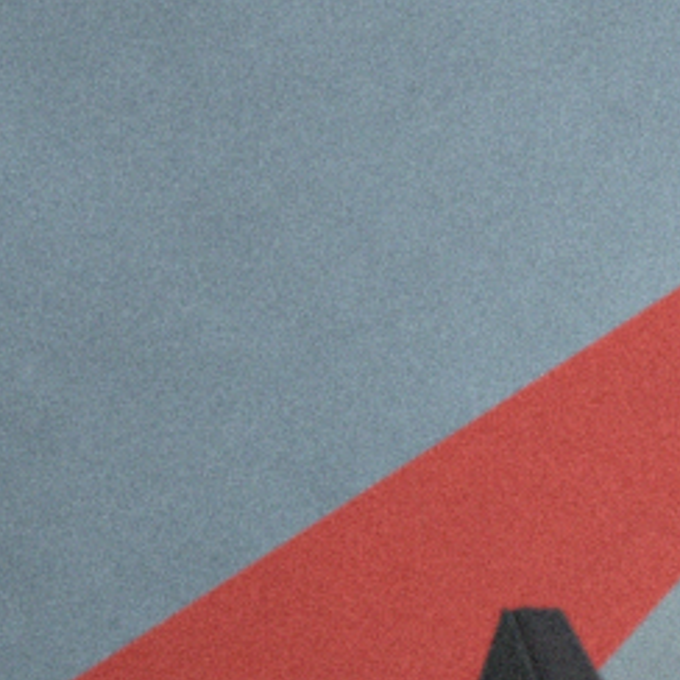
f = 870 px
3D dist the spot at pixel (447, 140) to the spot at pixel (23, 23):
12.5 cm
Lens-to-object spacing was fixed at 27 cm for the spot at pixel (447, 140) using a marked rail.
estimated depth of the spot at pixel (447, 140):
27 cm
